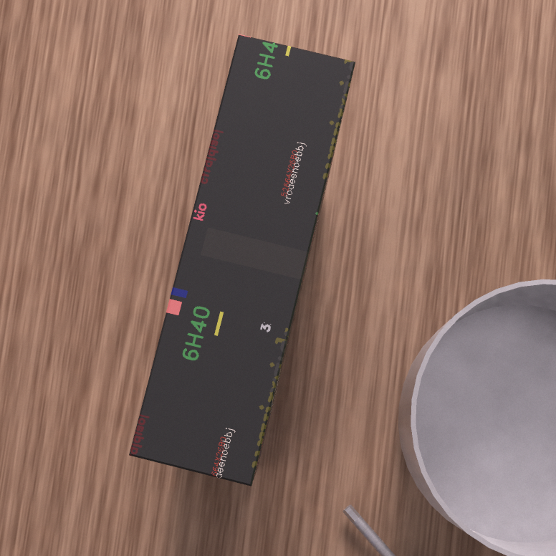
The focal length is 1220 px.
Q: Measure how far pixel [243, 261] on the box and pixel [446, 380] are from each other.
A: 0.33 m
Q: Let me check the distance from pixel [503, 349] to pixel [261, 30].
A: I get 0.28 m.
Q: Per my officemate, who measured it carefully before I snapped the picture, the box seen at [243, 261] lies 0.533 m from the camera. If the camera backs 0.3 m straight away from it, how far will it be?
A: It works out to 0.833 m.
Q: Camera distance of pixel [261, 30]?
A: It's 0.862 m away.
